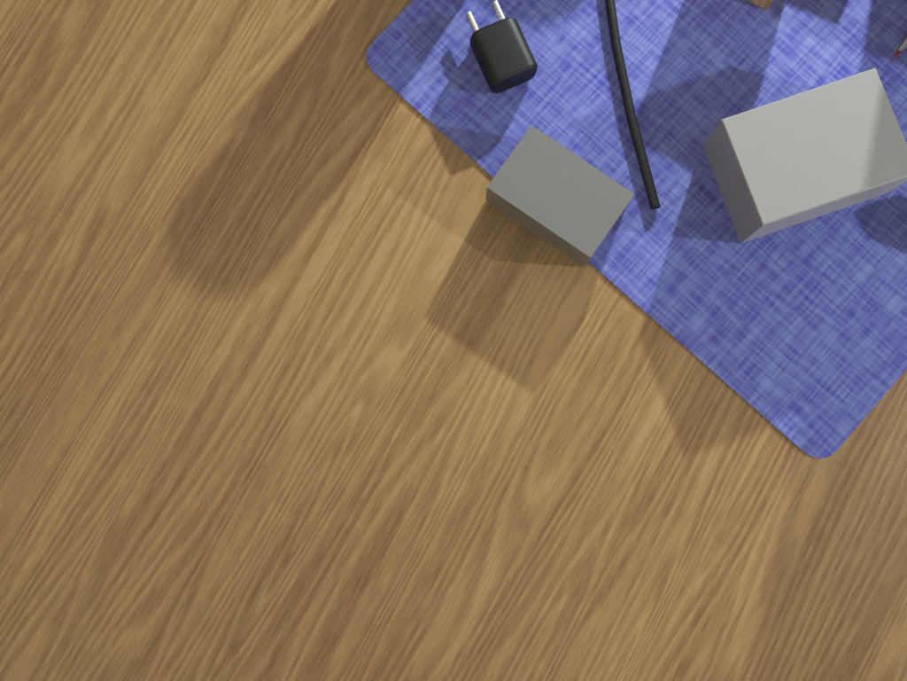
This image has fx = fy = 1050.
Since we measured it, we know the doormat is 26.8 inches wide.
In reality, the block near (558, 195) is 2.2 inches wide.
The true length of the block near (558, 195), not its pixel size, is 3.1 inches.
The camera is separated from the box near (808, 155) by 25.4 inches.
